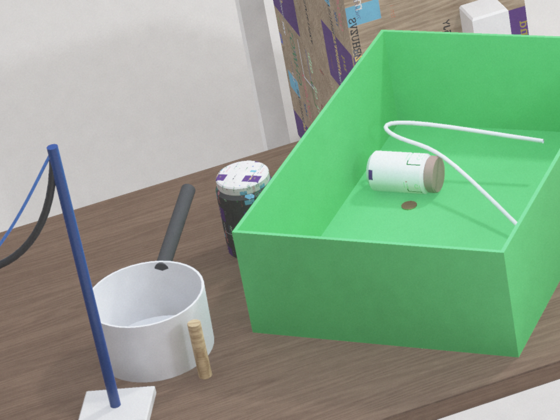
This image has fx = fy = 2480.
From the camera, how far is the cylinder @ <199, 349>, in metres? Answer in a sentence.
The distance between the lens and the cylinder @ <199, 349> is 3.44 m.
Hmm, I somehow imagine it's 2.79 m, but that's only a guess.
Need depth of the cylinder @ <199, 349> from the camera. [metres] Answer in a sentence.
The cylinder @ <199, 349> has a depth from the camera of 3.44 m.
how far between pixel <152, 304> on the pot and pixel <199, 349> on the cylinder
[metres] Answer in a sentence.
In the real scene, pixel <152, 304> on the pot and pixel <199, 349> on the cylinder are separated by 0.19 m, point to point.
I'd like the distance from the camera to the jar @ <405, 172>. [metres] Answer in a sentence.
The range from the camera to the jar @ <405, 172> is 3.77 m.
